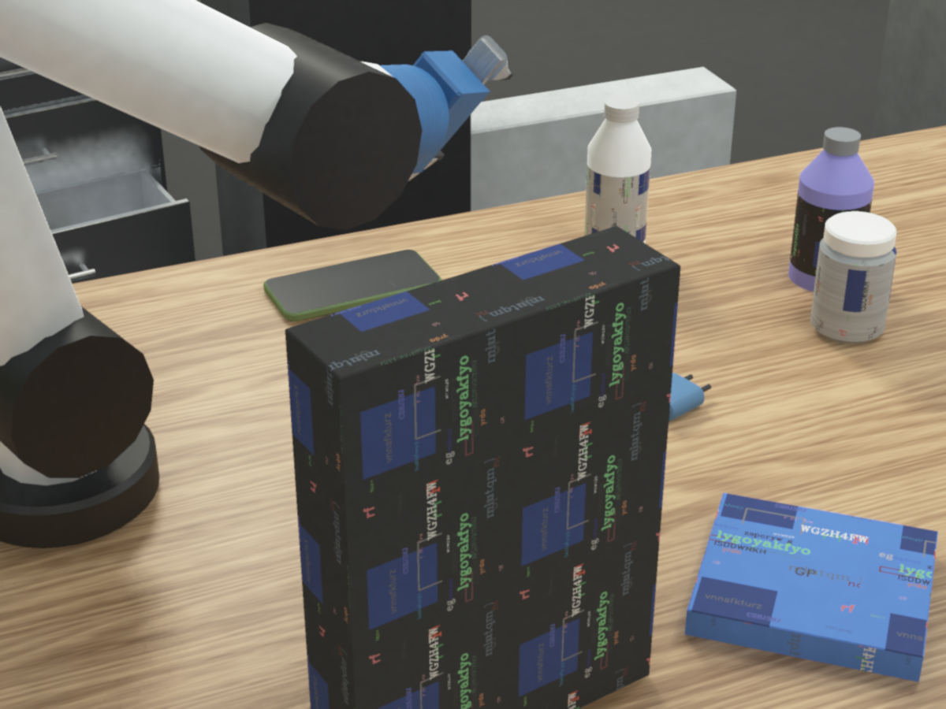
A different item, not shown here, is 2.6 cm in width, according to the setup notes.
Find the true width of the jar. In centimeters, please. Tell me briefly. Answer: Approximately 6 cm.
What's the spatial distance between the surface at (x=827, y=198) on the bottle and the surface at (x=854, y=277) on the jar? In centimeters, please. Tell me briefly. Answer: 9.6 cm
